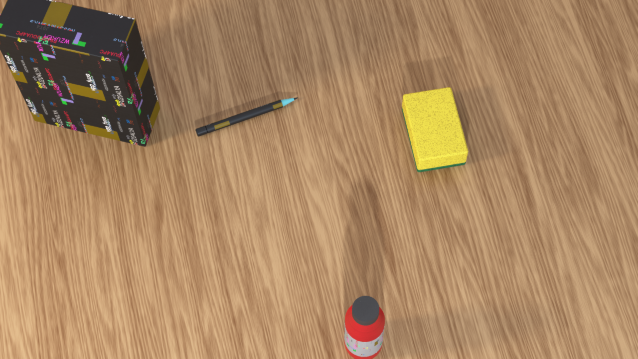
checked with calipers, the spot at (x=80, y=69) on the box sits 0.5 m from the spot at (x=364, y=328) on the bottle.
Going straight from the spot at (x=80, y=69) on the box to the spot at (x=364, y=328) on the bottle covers 0.5 m.
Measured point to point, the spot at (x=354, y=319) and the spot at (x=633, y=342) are 0.4 m apart.
